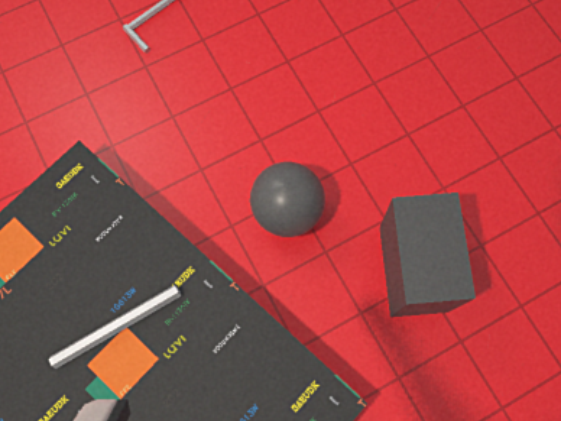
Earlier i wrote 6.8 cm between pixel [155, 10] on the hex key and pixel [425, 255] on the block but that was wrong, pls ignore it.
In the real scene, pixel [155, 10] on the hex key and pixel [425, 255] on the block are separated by 24.7 cm, point to point.
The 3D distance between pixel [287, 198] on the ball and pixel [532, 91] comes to 18.5 cm.
